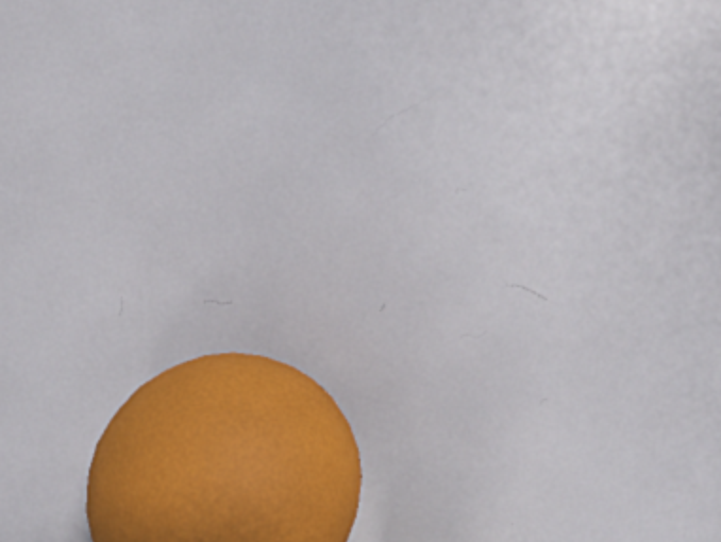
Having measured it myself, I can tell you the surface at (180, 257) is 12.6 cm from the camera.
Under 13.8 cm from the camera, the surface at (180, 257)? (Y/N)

Y.

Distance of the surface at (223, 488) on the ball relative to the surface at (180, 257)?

6.1 cm.

